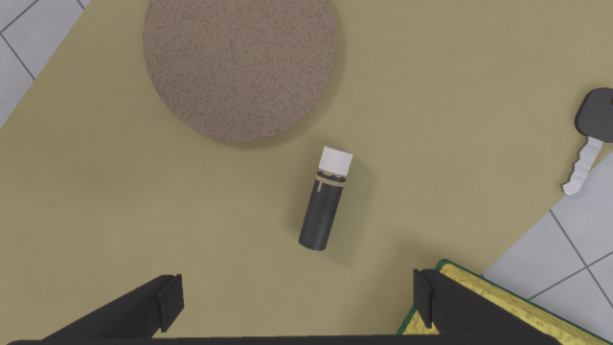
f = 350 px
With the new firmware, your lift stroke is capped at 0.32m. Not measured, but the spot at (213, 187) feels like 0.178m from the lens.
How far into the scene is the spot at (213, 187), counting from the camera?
0.186m.
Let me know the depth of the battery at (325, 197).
0.168m.
